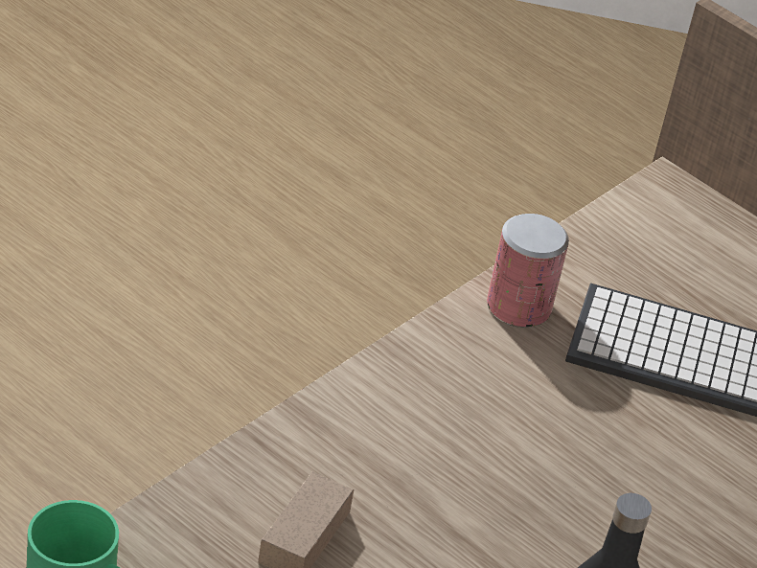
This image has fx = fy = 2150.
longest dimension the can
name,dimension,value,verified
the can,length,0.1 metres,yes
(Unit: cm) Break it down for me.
Physical size = 10.0 cm, as given
No estimate is needed, so the answer is 10.0 cm.
